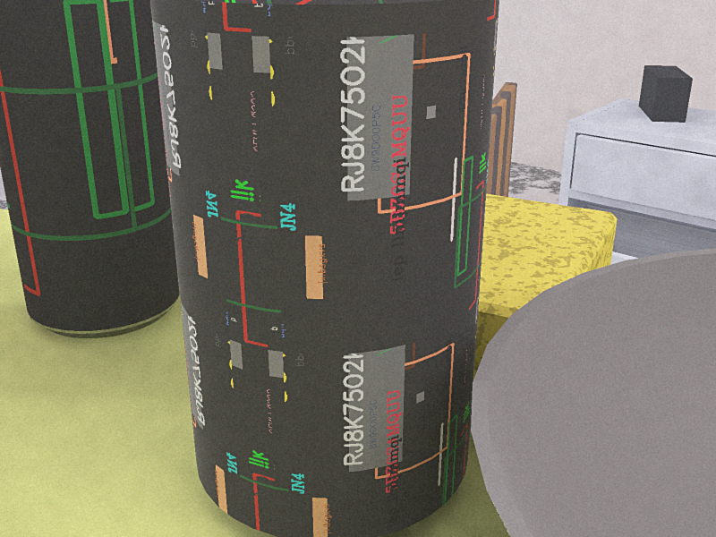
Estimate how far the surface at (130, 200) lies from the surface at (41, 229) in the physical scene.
29 millimeters
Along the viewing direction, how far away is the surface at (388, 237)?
147 millimeters
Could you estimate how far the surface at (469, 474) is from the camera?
204 millimeters
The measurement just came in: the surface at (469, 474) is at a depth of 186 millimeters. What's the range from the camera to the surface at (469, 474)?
186 millimeters
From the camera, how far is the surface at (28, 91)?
212 millimeters
